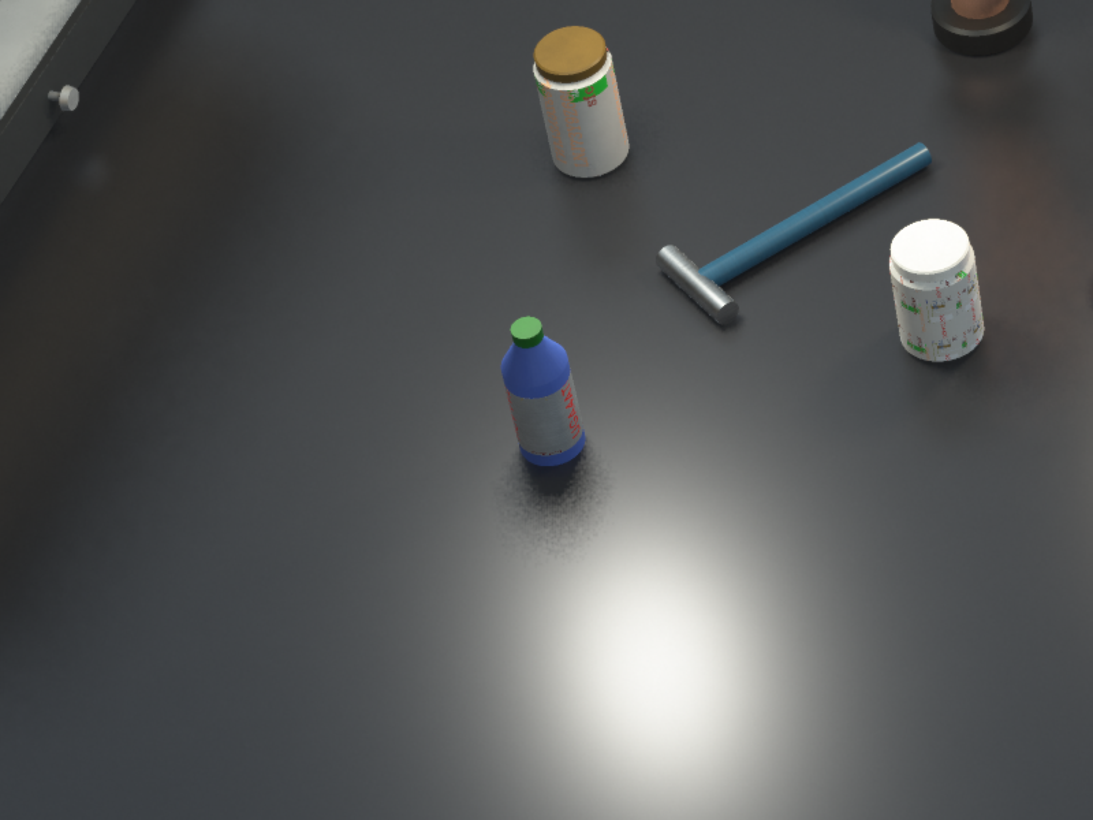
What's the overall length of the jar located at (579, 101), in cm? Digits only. 16
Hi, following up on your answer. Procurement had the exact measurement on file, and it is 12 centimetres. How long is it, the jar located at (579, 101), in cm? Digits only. 12
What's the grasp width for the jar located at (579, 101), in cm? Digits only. 6
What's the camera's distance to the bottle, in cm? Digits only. 342
